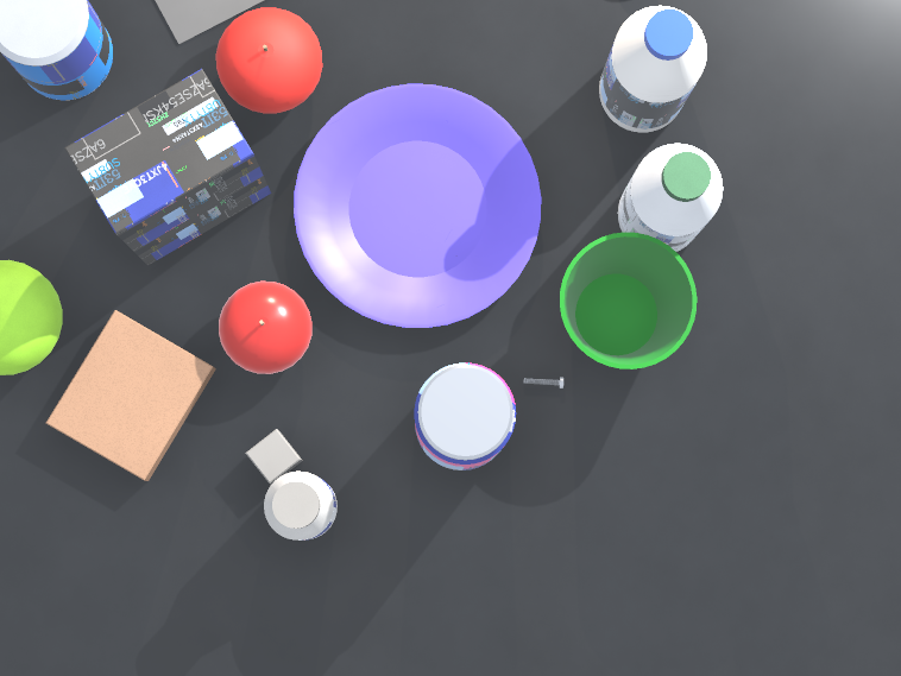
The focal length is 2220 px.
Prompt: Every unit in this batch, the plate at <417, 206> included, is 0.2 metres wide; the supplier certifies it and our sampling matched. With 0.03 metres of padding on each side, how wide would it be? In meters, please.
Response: That would be 0.26 metres.

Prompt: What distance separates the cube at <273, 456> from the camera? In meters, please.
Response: The cube at <273, 456> sits 1.77 metres from the camera.

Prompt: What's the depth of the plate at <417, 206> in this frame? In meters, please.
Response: Relative to the camera, the plate at <417, 206> sits at a depth of 1.83 metres.

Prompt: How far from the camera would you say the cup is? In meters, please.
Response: The camera is separated from the cup by 1.83 metres.

